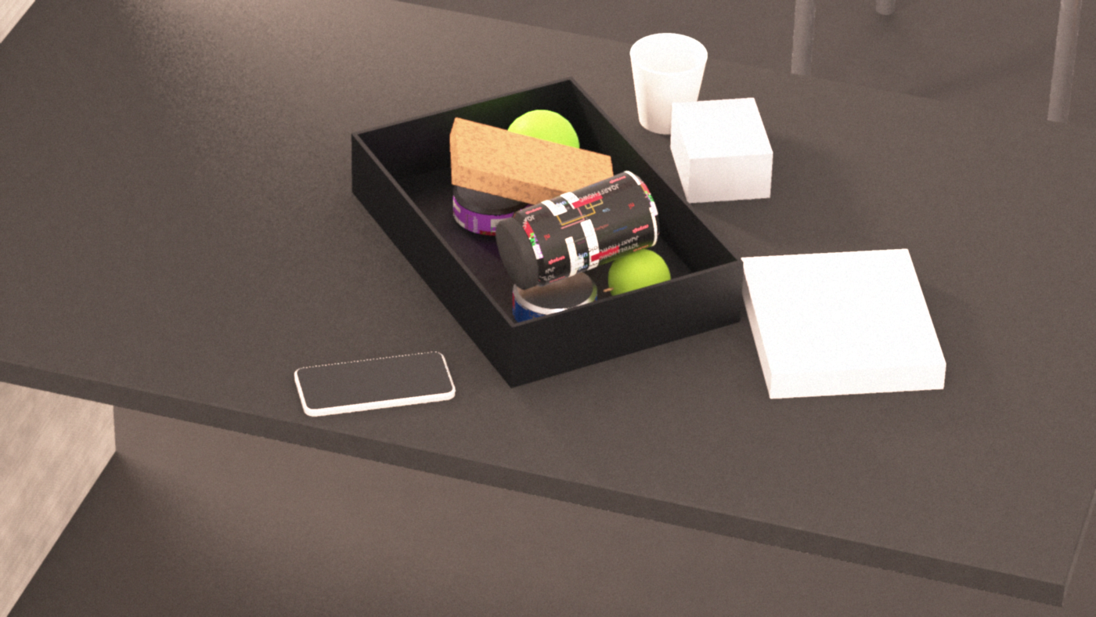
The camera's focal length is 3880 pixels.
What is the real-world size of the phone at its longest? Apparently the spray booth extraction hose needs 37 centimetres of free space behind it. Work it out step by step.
Distance ≈ 383.1 cm
Edges: (299, 393), (449, 374)
Span in the image = √((449 − 299)² + (393 − 374)²) = 151 px
True span = distance × span in the image / focal length = 383.1 × 151 / 3880 = 14.9 cm
